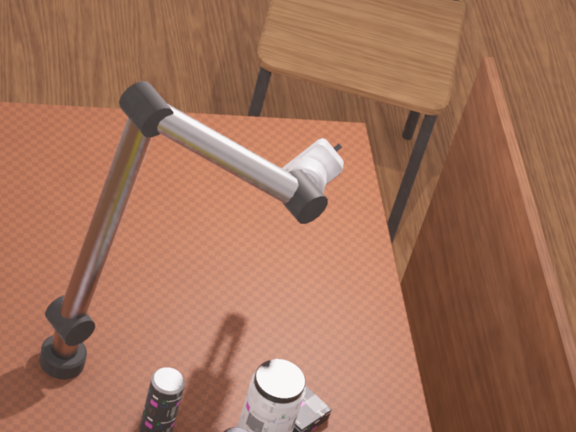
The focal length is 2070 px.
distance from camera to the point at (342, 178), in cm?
379 centimeters.

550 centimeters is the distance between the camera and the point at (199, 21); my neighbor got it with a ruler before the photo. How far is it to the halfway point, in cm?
275 centimeters.

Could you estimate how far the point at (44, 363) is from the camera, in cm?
345 centimeters.

